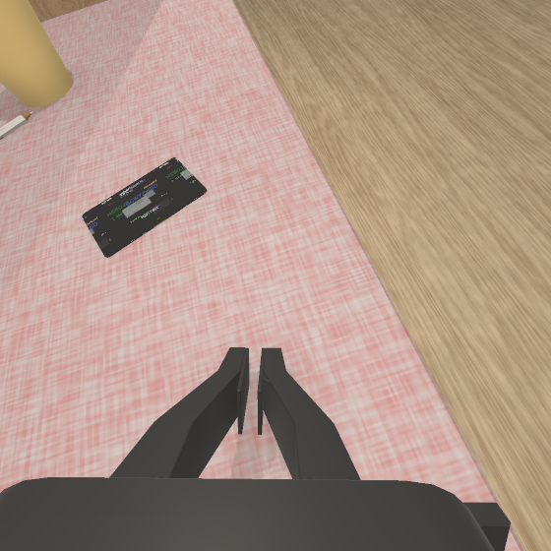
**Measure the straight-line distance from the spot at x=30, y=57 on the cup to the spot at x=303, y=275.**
13.5 in

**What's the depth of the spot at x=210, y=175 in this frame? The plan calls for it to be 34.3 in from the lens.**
9.7 in

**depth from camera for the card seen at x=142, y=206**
9.4 in

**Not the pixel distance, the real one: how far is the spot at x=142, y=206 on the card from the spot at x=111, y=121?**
5 in

